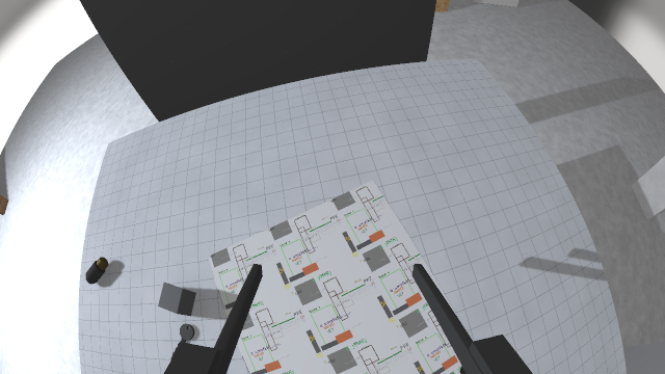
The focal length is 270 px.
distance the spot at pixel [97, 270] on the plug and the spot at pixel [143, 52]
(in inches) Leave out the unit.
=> 18.4
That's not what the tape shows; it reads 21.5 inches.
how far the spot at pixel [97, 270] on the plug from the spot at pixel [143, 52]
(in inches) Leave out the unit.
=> 21.5
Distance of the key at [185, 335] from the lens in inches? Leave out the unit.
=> 10.7
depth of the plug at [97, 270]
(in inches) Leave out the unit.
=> 11.8
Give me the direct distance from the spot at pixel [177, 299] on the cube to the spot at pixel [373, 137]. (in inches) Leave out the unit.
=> 13.8
